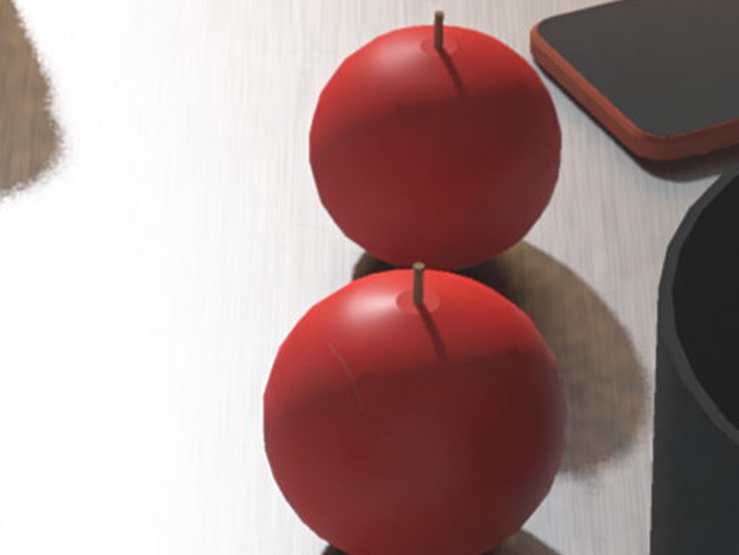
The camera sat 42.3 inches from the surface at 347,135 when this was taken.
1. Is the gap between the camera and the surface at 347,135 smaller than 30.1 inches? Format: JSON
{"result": false}
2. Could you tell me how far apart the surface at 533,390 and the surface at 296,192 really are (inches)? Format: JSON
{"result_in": 6.8}
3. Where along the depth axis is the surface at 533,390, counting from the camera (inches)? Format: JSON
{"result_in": 38.3}
